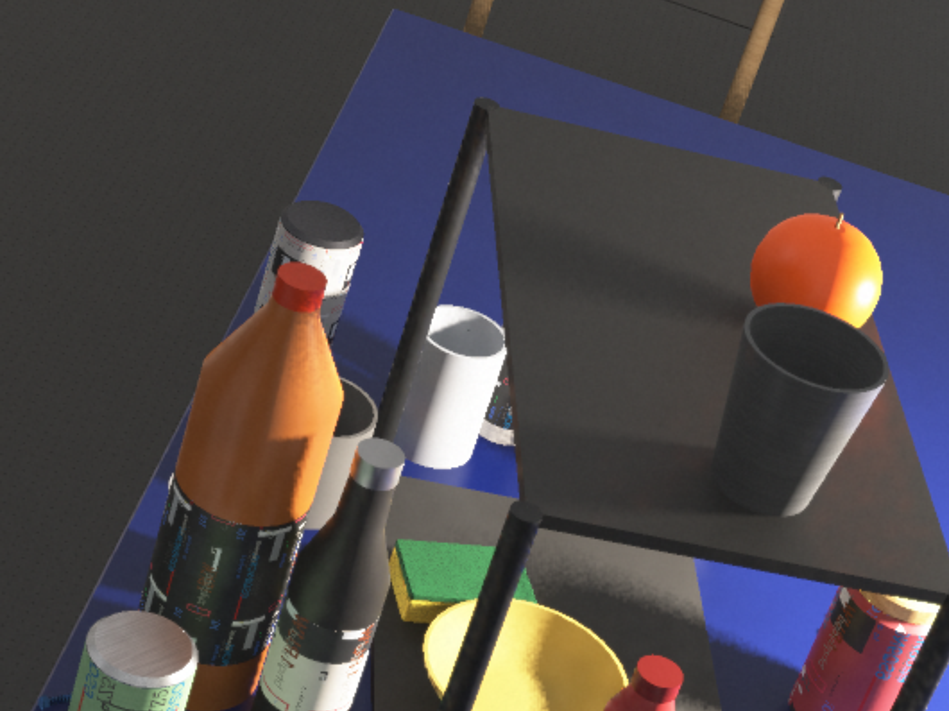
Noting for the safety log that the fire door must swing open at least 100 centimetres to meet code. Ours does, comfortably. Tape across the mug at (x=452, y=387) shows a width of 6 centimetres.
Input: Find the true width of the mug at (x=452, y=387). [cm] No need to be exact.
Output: 6
